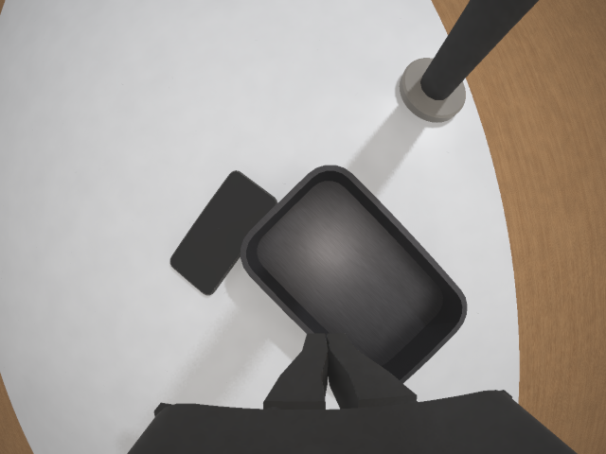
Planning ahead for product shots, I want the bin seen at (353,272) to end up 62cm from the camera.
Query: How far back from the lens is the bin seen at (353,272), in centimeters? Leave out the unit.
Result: 38
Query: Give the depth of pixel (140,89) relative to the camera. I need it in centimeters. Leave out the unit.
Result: 40
